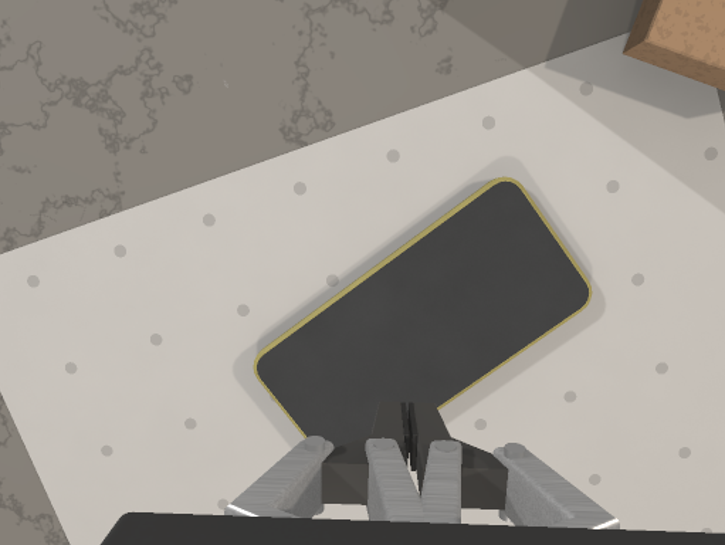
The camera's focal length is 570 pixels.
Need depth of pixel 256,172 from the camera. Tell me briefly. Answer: About 271 mm from the camera.
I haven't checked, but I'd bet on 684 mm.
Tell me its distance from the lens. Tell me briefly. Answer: About 271 mm from the camera.
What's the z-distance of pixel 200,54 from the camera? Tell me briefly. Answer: Around 265 mm.
